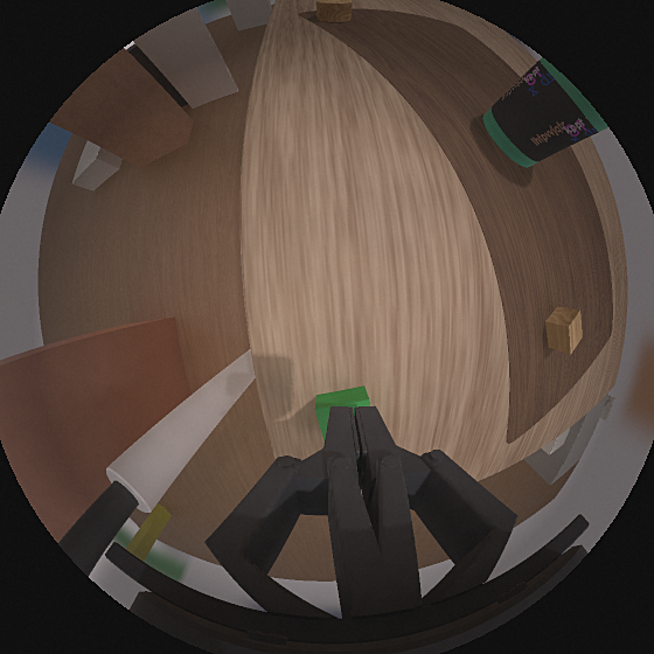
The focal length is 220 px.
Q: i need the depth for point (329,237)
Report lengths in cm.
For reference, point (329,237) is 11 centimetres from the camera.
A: 11 centimetres
